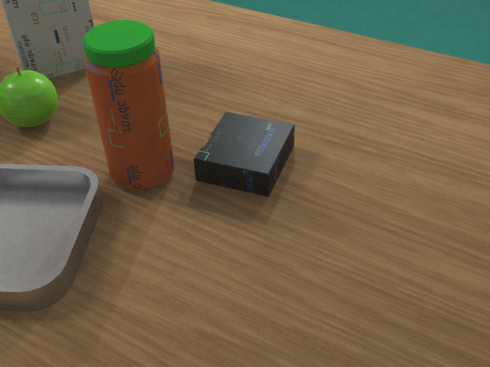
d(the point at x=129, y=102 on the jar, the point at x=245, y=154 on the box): 121 millimeters
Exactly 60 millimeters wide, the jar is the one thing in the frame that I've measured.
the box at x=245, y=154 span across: 80 millimeters
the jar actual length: 153 millimeters
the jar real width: 60 millimeters
